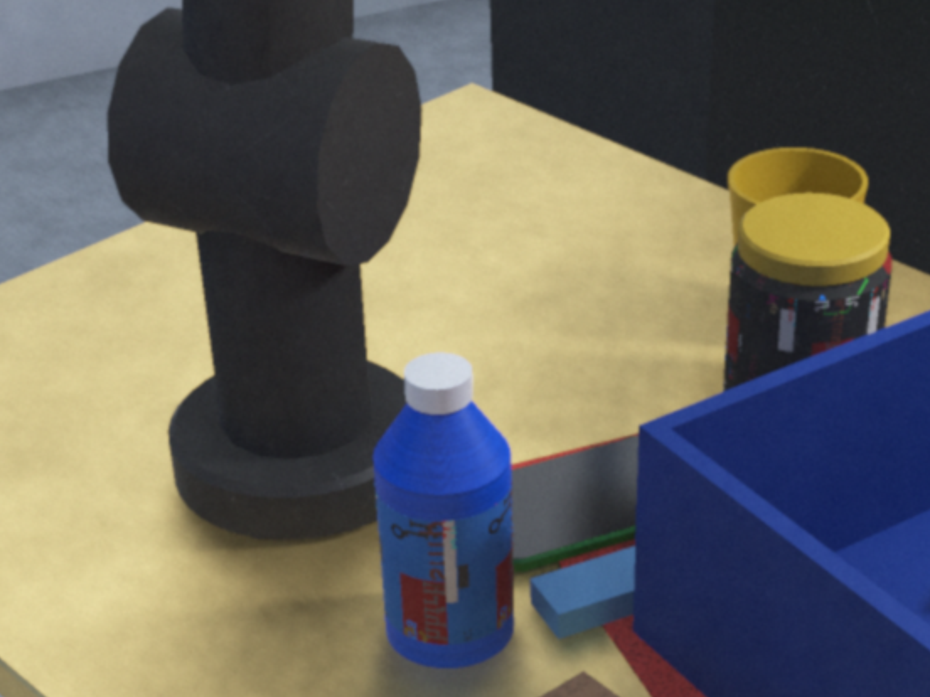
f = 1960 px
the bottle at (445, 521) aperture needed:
6.1 centimetres
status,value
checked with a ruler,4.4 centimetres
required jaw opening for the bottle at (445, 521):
4.4 centimetres
